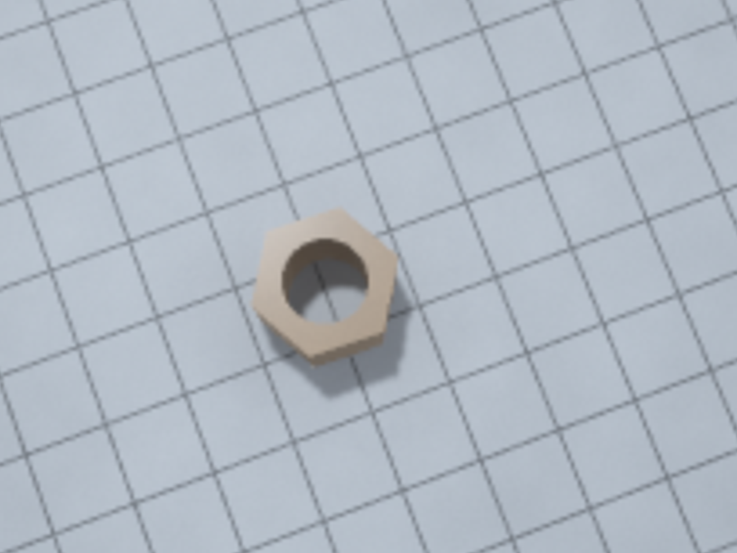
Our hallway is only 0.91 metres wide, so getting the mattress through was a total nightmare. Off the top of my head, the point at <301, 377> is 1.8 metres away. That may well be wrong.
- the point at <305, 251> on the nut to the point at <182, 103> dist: 0.04 metres
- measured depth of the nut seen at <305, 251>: 0.17 metres
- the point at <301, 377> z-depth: 0.17 metres
